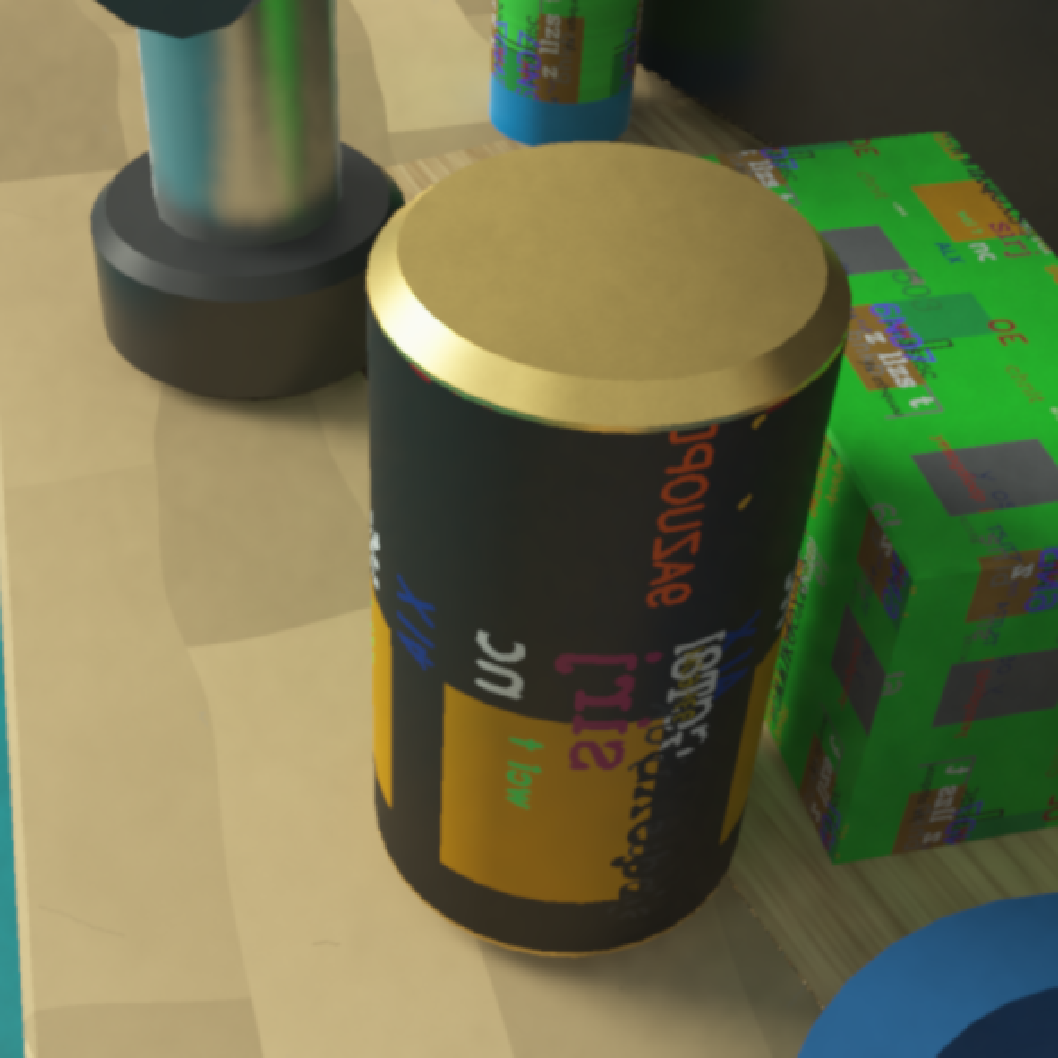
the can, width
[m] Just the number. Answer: 0.063
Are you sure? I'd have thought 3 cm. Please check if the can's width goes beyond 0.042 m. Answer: Yes.
